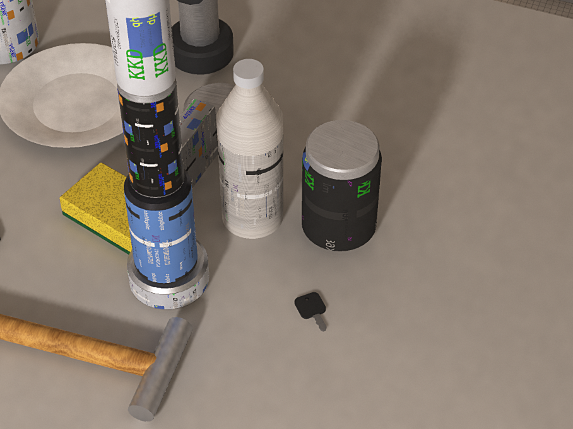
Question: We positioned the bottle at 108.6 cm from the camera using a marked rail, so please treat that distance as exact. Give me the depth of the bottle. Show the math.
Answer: Distance = 108.6 cm (as stated)
Answer: 108.6 cm
